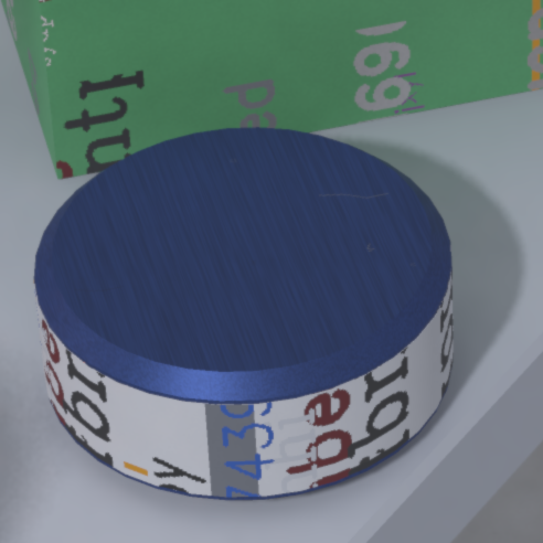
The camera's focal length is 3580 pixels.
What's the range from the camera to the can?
I'd estimate 71.1 centimeters.
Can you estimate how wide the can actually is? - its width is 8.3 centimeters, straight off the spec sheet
That's given as 8.3 centimeters.
